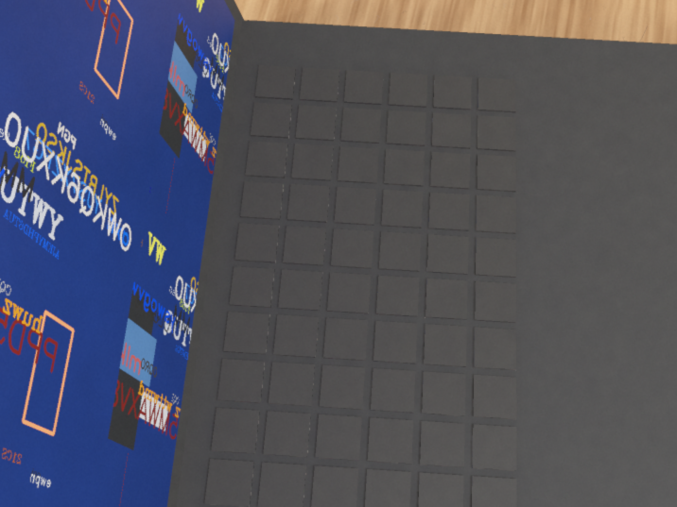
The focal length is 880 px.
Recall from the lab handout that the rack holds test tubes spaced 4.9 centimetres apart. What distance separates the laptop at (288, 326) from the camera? 33.7 centimetres
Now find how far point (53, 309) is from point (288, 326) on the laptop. 11.5 centimetres
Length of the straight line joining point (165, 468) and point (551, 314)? 15.5 centimetres
